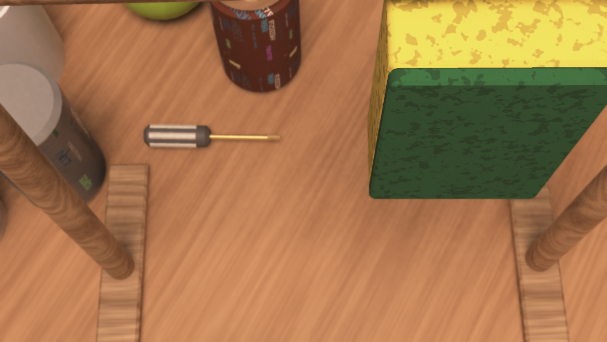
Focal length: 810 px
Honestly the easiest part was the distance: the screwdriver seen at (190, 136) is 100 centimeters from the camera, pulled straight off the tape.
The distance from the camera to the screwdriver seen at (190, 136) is 100 centimeters.
